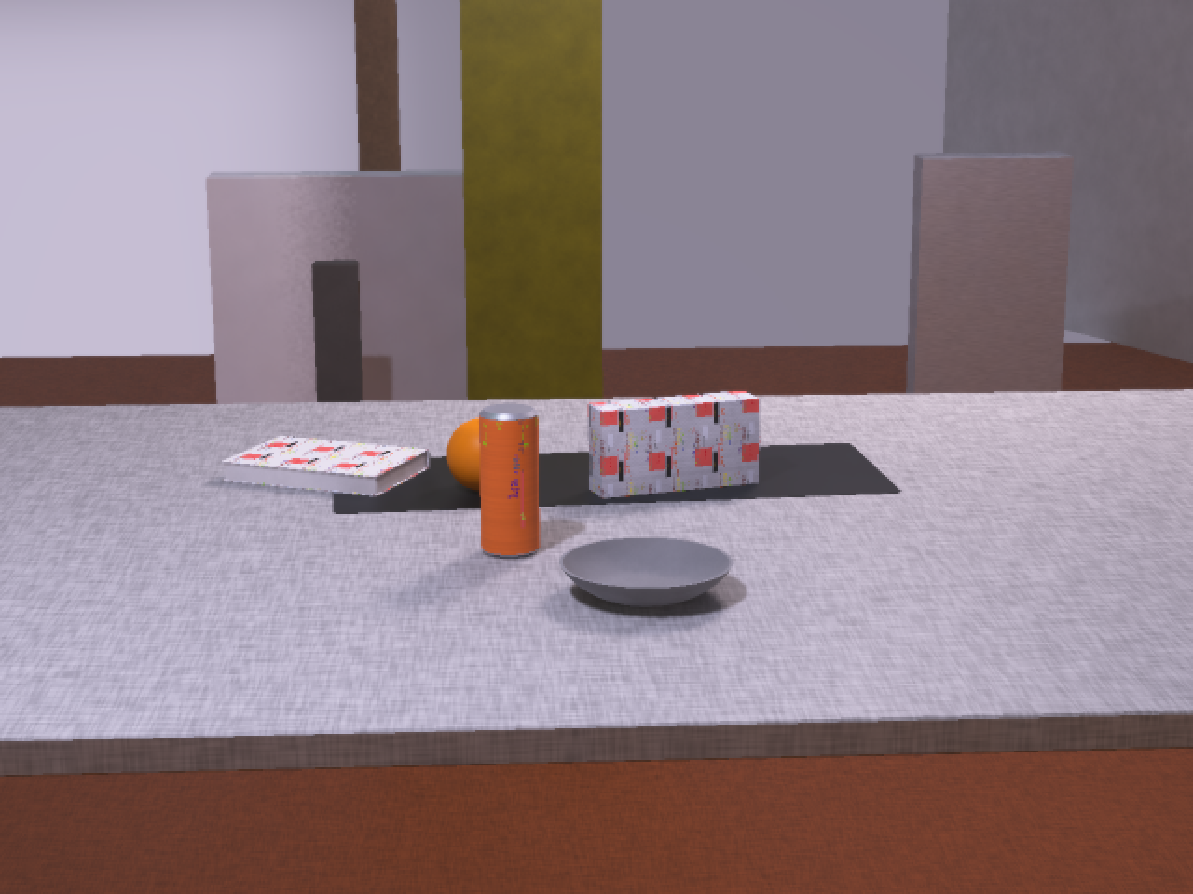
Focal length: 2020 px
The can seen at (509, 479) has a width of 0.05 meters.
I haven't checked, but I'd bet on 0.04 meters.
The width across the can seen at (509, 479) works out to 0.05 meters.
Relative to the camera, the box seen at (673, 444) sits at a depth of 2.03 meters.
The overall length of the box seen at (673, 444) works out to 0.18 meters.
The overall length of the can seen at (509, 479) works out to 0.14 meters.
